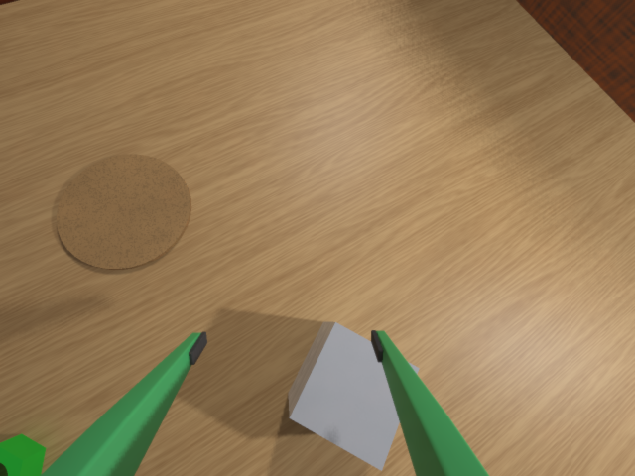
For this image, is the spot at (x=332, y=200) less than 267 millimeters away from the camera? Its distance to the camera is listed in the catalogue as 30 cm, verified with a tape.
no

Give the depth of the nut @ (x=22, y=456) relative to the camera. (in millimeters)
198

